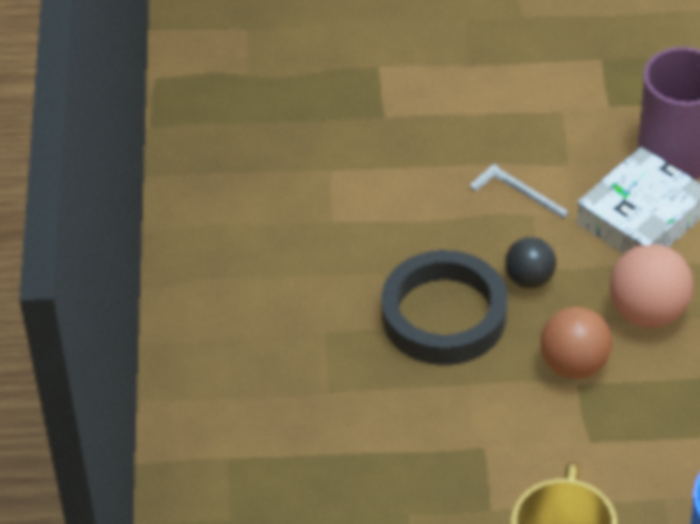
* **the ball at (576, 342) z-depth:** 1.89 meters
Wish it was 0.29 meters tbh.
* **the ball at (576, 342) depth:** 1.89 meters
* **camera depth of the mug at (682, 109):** 1.99 meters
